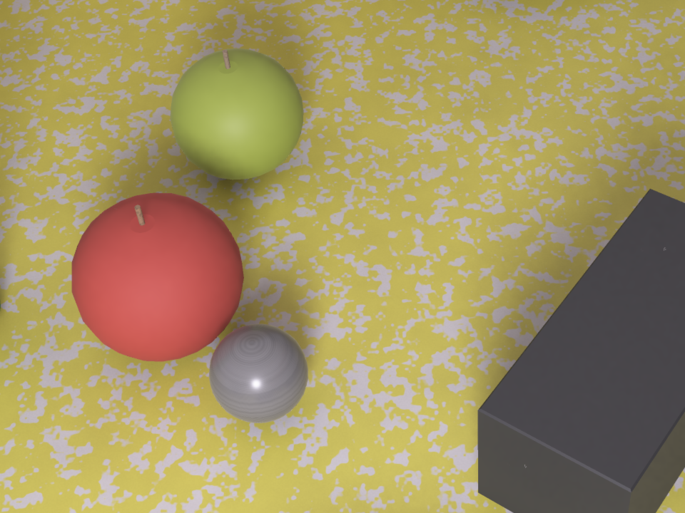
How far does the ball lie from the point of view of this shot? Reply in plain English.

52.4 centimeters from the camera.

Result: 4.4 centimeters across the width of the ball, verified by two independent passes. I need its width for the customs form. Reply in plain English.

4.4 centimeters

